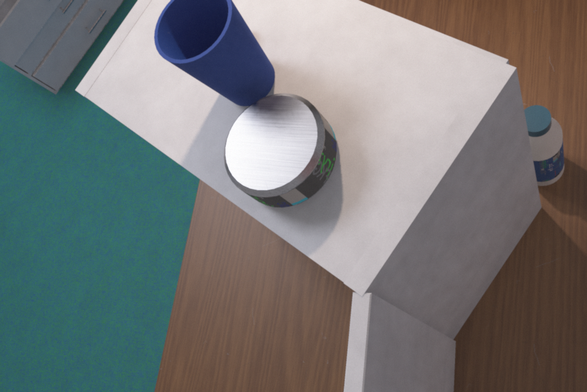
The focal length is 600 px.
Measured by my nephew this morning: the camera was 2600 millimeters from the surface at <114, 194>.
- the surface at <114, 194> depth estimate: 2600 millimeters
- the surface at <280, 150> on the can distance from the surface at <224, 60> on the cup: 98 millimeters
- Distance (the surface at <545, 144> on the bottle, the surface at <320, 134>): 387 millimeters
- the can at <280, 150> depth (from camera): 555 millimeters
